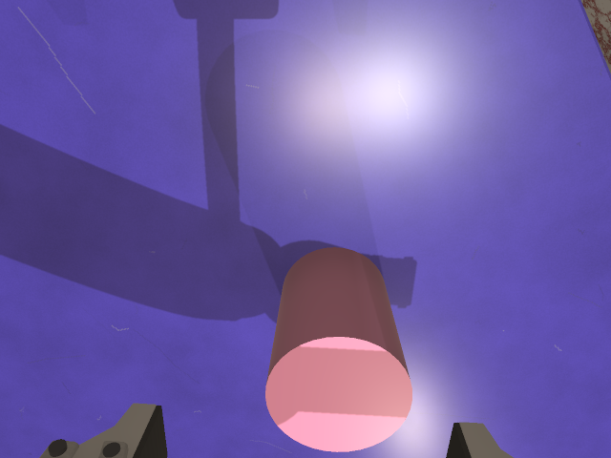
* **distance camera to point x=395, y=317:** 24.4 centimetres
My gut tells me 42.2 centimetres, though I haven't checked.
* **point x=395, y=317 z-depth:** 24.4 centimetres
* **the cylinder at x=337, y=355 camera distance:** 16.1 centimetres
